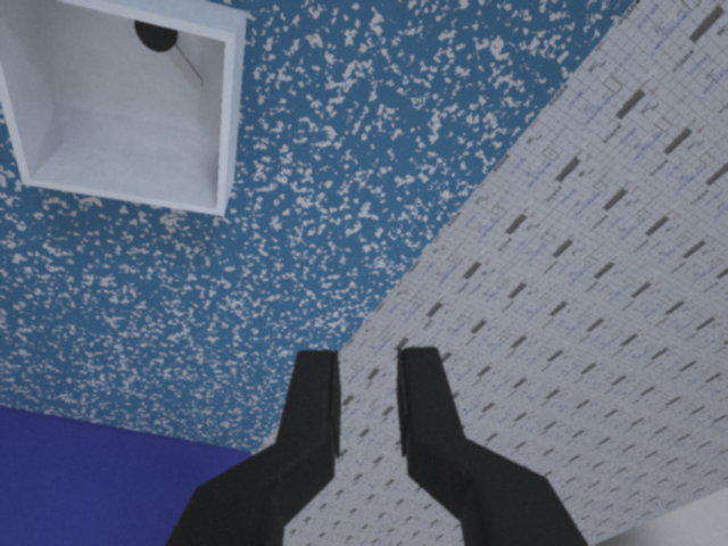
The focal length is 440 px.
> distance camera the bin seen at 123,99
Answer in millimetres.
approx. 306 mm
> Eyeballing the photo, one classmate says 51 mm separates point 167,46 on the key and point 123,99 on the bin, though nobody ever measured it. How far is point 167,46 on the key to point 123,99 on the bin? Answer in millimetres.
approx. 53 mm
